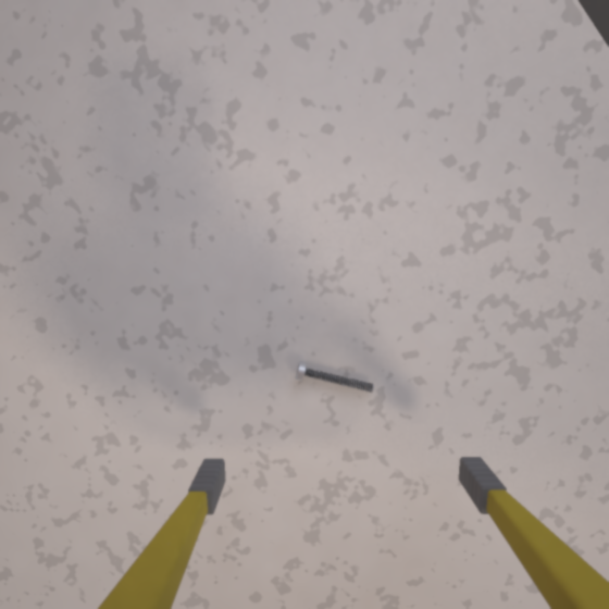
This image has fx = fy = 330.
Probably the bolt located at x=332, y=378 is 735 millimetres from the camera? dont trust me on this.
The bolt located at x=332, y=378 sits 132 millimetres from the camera.
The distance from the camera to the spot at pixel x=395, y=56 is 118 millimetres.
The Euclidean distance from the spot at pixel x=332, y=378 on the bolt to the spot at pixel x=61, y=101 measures 145 millimetres.
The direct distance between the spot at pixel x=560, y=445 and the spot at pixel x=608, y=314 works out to 58 millimetres.
